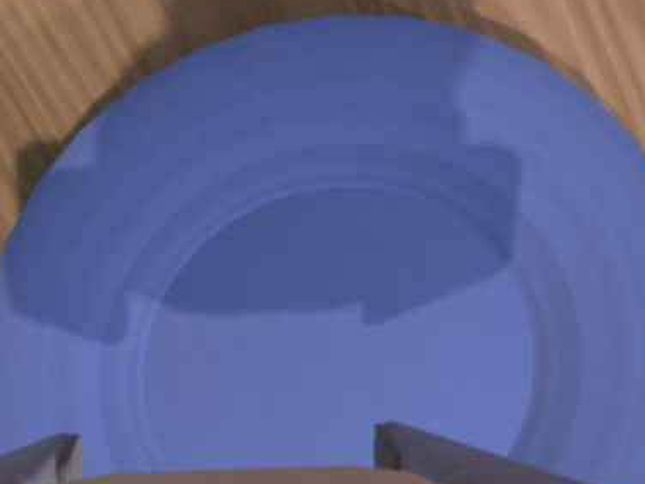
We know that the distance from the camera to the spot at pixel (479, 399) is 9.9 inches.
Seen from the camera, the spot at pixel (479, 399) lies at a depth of 9.9 inches.
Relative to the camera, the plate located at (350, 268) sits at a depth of 9.3 inches.
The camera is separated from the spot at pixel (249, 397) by 9.4 inches.
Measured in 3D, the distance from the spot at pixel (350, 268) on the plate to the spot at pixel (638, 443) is 4.4 inches.
